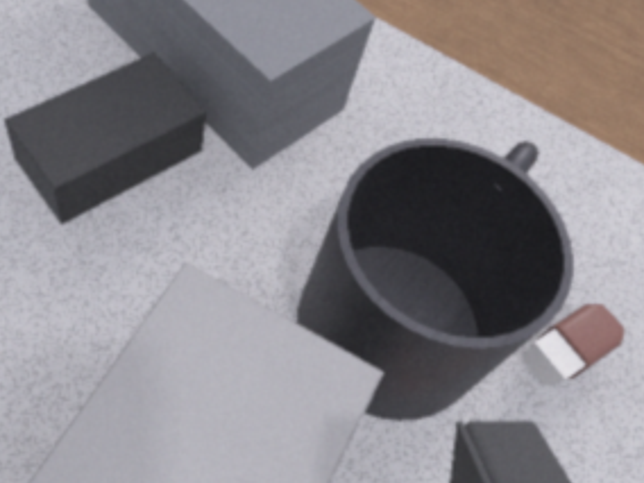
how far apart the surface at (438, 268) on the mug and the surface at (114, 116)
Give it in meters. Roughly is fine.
0.15 metres
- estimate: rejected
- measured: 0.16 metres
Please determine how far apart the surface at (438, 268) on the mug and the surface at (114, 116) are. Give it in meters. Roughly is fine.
0.16 metres
